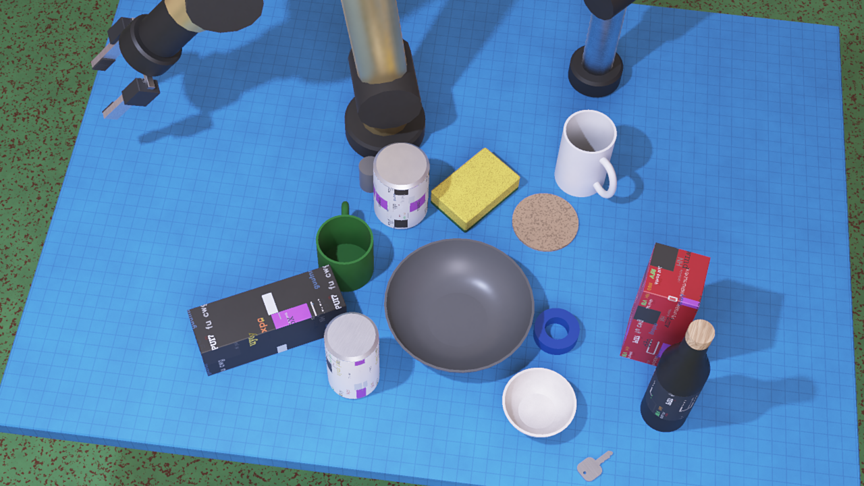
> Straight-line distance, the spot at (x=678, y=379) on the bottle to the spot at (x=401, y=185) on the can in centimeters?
about 44 centimeters
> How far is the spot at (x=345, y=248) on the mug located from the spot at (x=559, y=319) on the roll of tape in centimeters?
about 30 centimeters
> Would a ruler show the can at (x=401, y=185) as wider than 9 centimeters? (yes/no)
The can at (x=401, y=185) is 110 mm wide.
yes
